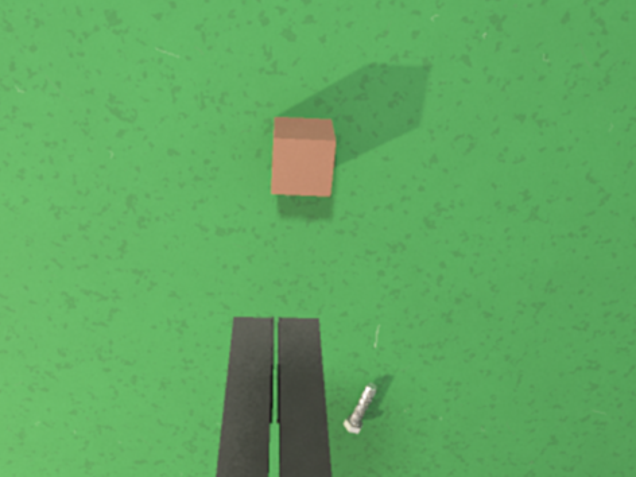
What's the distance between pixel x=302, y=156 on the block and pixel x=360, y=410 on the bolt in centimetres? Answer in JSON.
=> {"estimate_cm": 16.7}
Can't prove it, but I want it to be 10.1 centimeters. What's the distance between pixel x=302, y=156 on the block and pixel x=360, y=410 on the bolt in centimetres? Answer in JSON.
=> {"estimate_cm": 16.7}
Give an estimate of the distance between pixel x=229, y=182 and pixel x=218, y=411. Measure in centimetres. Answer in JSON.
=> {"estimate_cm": 14.9}
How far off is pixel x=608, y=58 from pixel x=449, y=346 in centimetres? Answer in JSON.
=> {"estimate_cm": 16}
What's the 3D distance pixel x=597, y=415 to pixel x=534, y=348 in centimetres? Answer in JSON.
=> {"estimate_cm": 7}
